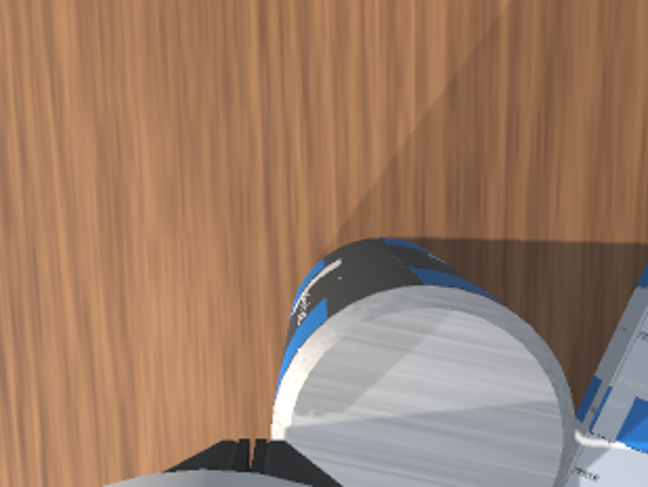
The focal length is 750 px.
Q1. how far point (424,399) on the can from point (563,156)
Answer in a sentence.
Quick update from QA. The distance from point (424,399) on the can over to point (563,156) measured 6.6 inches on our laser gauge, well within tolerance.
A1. You said it's 6.6 inches.

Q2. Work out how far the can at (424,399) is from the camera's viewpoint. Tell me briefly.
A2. 6.9 inches.

